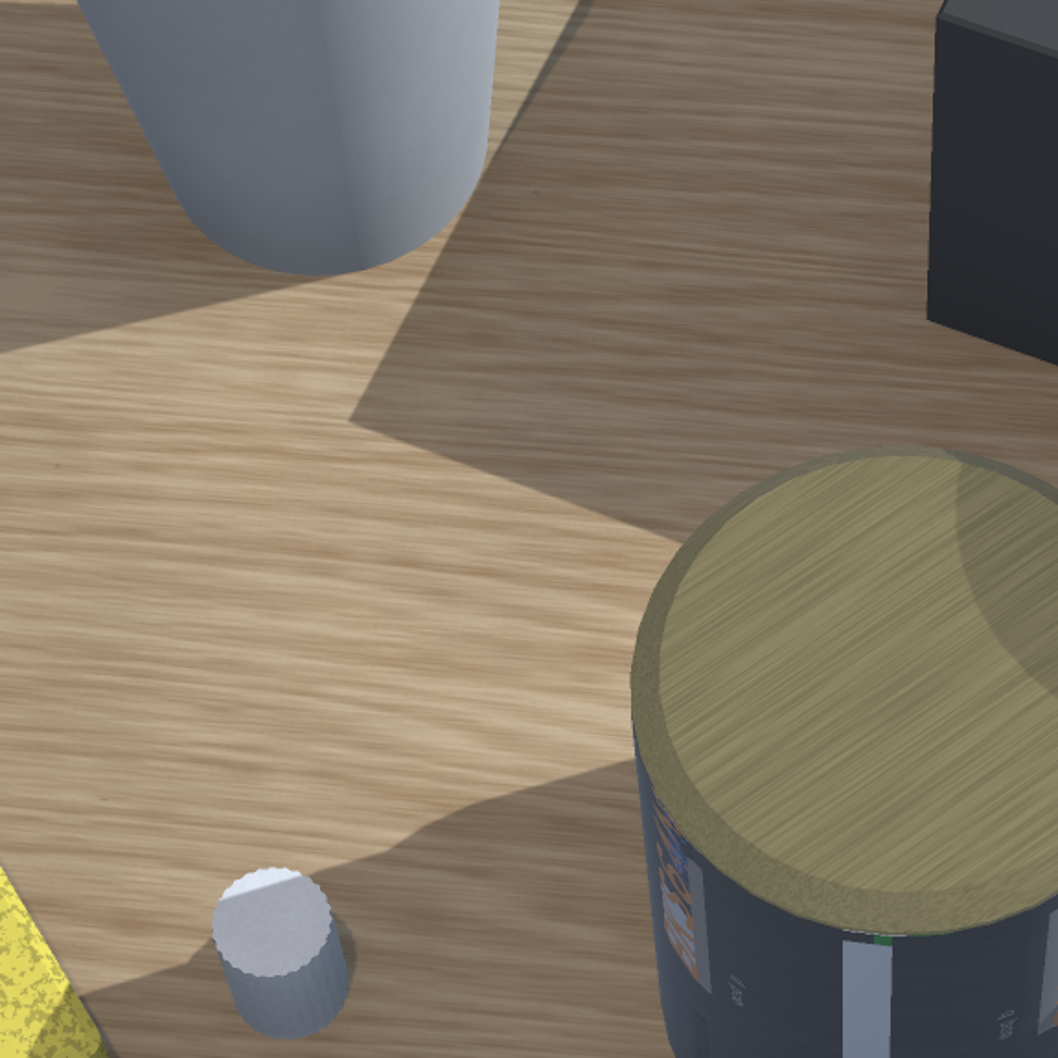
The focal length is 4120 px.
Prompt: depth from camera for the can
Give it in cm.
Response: 54.3 cm

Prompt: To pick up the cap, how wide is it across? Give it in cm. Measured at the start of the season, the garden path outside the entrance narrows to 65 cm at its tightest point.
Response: 1.8 cm

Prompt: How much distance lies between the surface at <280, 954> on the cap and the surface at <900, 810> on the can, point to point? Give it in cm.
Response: 12.7 cm

